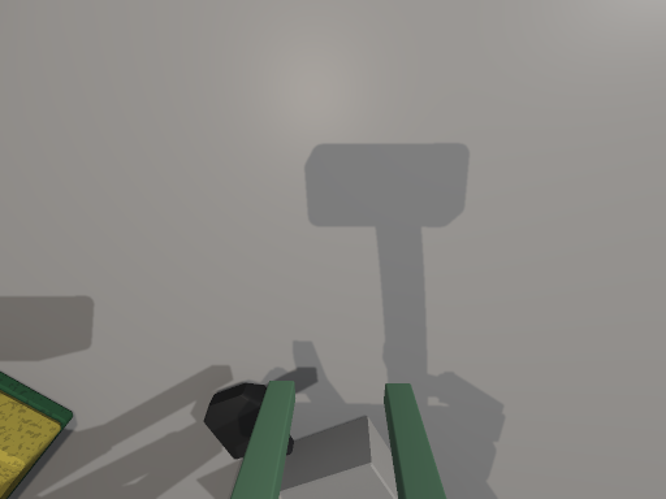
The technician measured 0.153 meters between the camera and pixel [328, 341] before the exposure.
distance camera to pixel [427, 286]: 0.14 meters
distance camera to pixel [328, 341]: 0.153 meters
